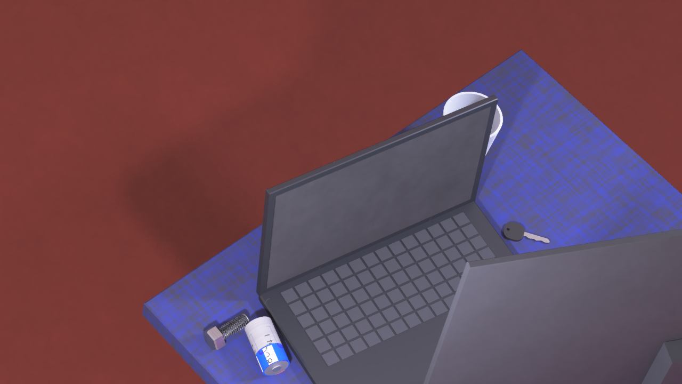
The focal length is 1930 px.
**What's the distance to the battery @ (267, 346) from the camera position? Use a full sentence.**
Relative to the camera, the battery @ (267, 346) sits at a depth of 221 centimetres.

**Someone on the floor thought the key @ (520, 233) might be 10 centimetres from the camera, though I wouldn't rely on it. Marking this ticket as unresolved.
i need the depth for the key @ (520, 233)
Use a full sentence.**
Seen from the camera, the key @ (520, 233) lies at a depth of 238 centimetres.

